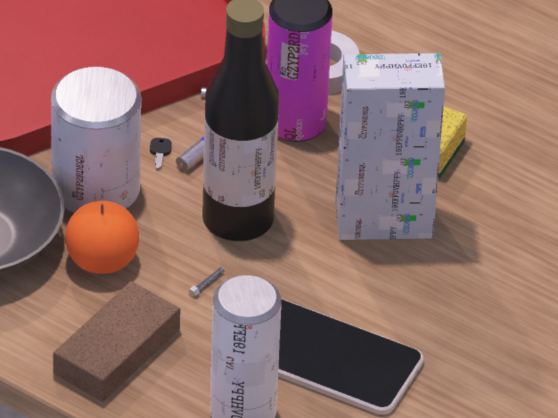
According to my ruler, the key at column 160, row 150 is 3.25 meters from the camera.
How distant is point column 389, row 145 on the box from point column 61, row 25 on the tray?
0.35 meters.
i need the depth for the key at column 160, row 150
3.25 meters.
